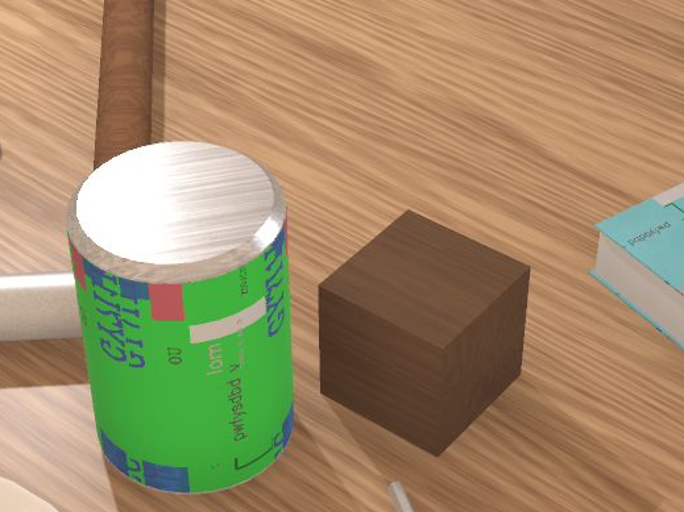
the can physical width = 7.2 centimeters
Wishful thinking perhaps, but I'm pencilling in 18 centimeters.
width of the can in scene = 7.2 centimeters
